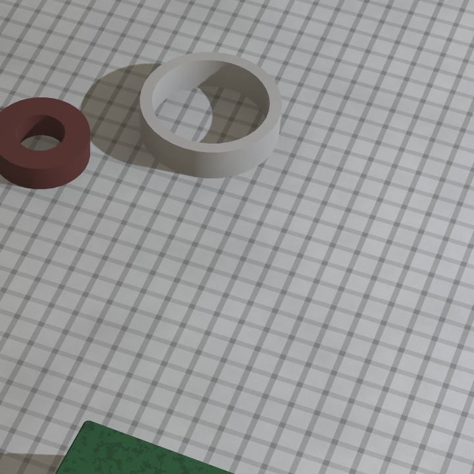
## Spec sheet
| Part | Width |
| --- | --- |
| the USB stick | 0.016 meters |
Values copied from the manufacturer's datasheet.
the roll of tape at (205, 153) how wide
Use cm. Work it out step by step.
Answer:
Depth ≈ 137.3 cm
Endpoints: (139, 115), (280, 115)
Apparent span = 280 - 139 = 141 px
Focal length ≈ 2140 px
Real span = depth × apparent span / focal length = 137.3 × 141 / 2140 = 9.0 cm
